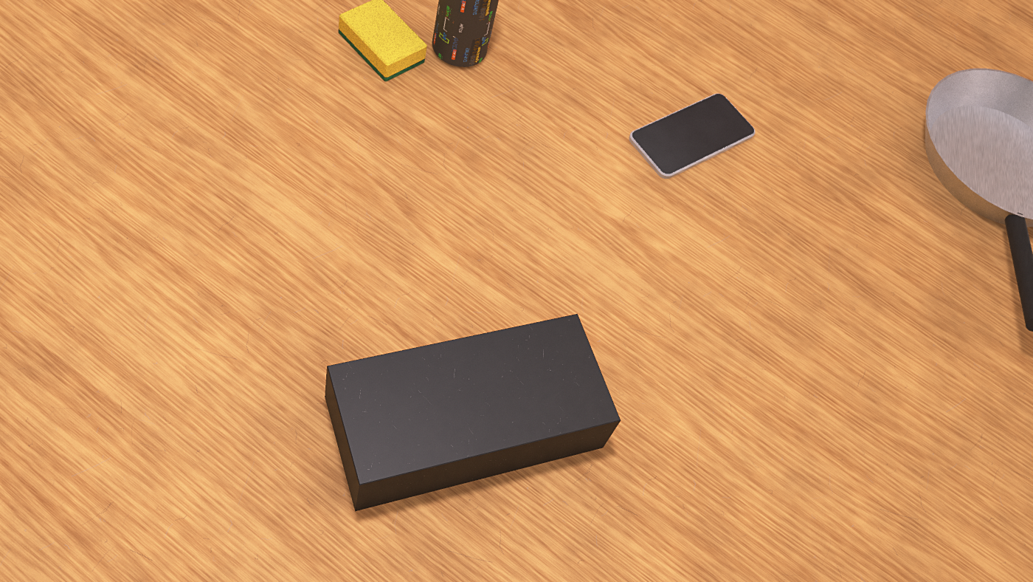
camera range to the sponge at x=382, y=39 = 117.7 cm
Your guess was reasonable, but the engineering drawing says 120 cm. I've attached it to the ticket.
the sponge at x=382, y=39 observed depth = 120 cm
